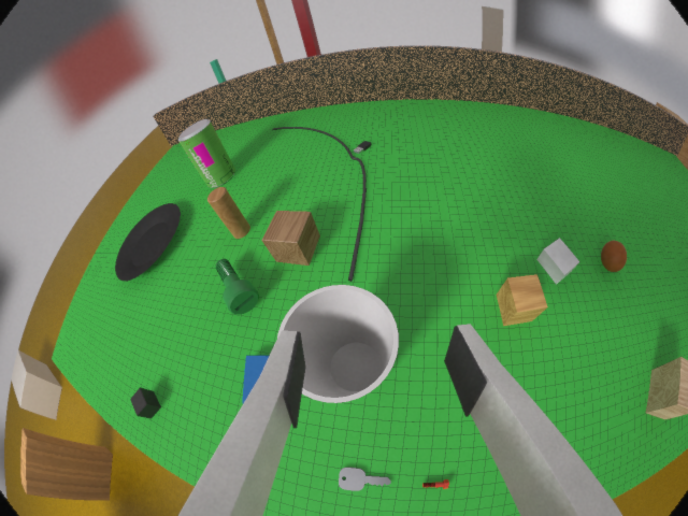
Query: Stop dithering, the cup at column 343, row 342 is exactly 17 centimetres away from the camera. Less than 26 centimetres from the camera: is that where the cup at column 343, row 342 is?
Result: yes
